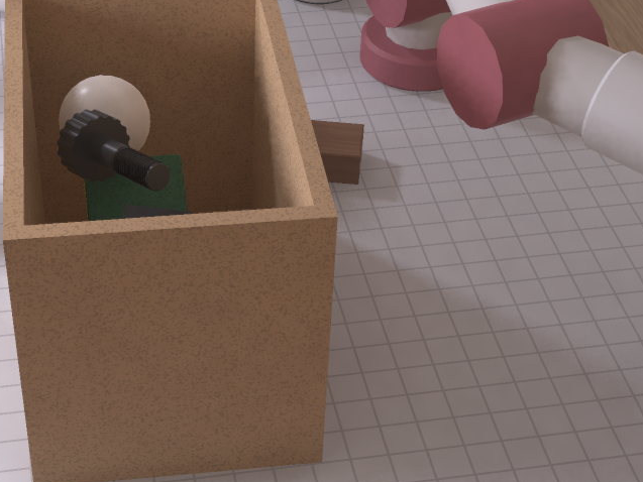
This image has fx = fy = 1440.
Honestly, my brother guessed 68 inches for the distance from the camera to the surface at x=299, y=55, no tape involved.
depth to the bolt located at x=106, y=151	38 inches
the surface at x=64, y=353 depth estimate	36 inches
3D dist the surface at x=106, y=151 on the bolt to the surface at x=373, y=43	18 inches
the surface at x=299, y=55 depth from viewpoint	56 inches
